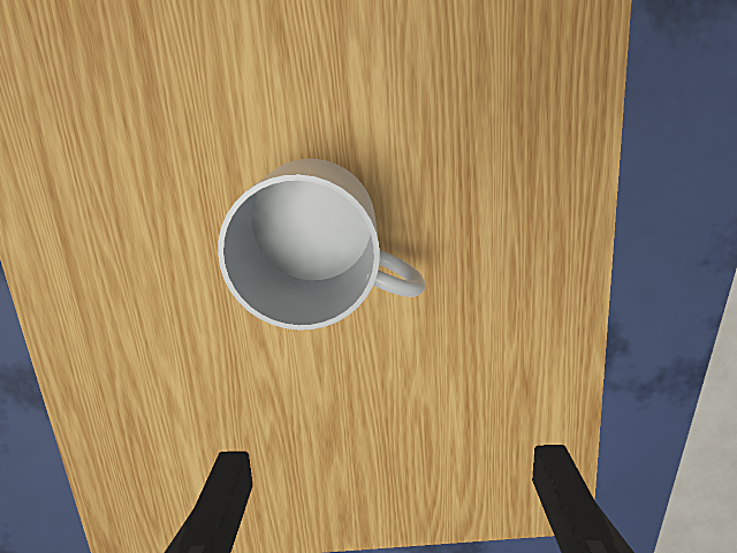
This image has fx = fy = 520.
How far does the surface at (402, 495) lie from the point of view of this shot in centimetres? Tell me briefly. The depth of the surface at (402, 495) is 44.7 cm.
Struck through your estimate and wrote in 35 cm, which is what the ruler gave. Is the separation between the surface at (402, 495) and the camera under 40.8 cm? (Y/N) Y
